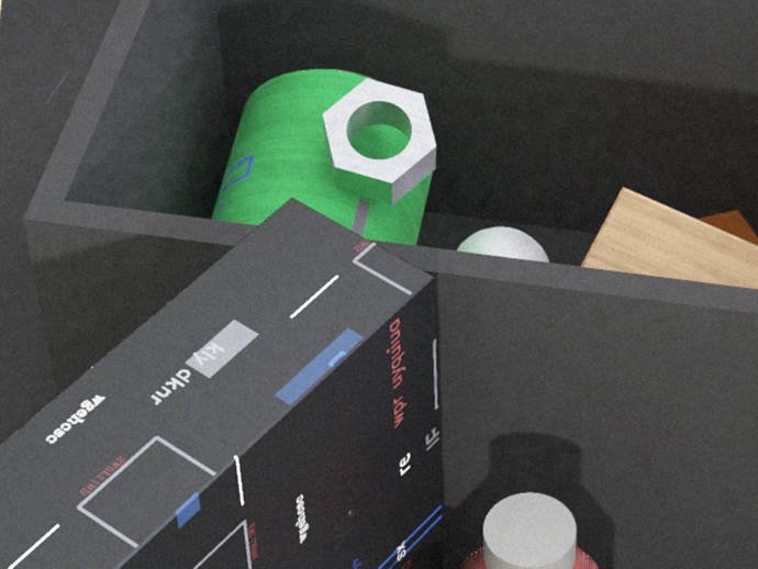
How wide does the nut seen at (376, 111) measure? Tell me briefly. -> 3.9 centimetres wide.
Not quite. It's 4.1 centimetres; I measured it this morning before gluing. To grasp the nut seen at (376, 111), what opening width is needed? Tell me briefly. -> 4.1 centimetres
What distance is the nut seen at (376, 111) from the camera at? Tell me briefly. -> That's 100 centimetres.
